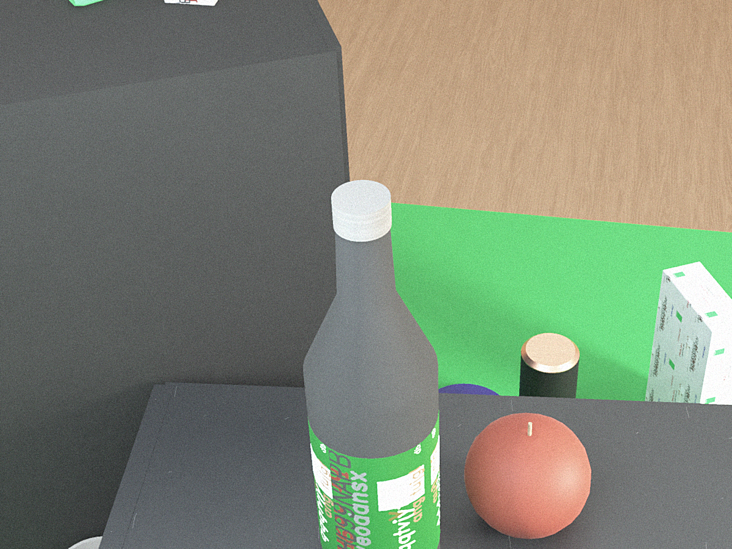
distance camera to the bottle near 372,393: 65.4 centimeters
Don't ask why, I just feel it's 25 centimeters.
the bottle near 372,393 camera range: 65.4 centimeters
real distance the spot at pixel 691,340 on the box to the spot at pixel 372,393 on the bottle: 54.3 centimeters
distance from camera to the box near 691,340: 111.1 centimeters
